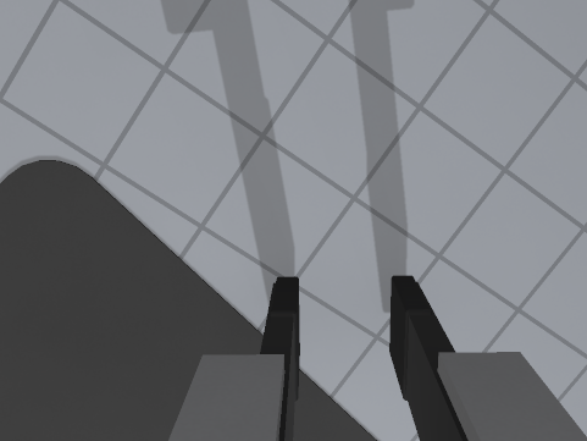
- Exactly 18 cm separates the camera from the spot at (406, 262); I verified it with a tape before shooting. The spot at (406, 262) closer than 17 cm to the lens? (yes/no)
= No.
